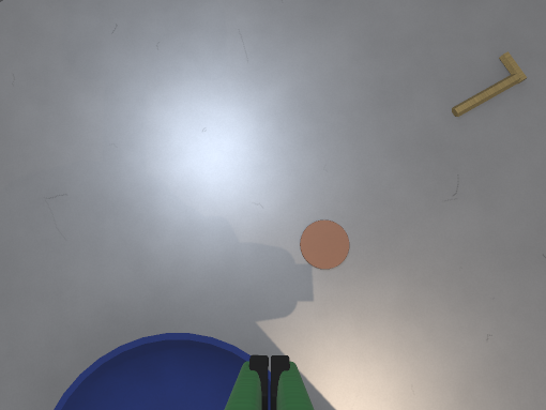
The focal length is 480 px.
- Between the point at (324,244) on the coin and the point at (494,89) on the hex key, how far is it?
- Around 127 mm
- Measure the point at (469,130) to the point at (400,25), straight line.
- Around 72 mm
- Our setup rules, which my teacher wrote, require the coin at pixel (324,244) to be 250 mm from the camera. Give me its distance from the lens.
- Around 252 mm
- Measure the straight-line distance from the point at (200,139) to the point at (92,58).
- Around 81 mm
